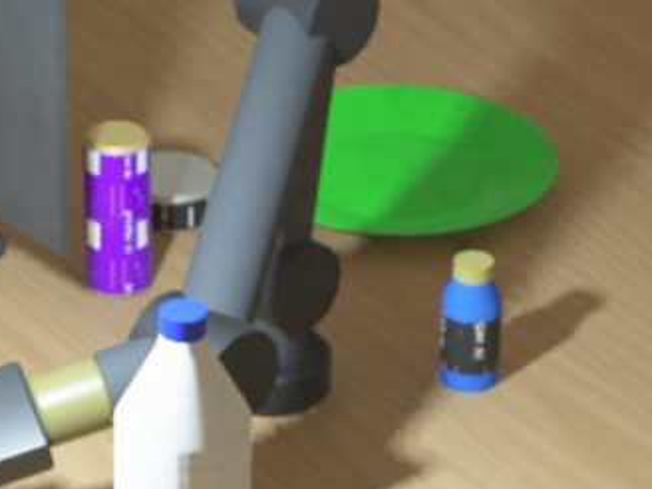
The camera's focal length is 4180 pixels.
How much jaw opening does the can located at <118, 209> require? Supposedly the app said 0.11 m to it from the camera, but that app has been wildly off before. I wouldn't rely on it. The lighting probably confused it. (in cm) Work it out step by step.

Depth ≈ 326.2 cm
Edge pixels: (84, 209), (150, 209)
Apparent size = 150 - 84 = 66 px
Real size = depth * apparent size / focal length = 326.2 * 66 / 4180 = 5.2 cm
